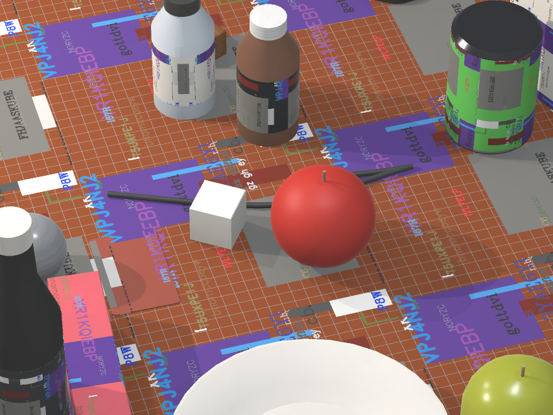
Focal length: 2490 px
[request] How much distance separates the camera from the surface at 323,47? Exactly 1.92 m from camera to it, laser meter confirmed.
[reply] 1.92 m.
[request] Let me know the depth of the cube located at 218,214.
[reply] About 1.74 m.
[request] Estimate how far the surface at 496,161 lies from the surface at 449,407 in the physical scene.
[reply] About 0.24 m.
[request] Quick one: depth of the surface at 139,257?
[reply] About 1.75 m.
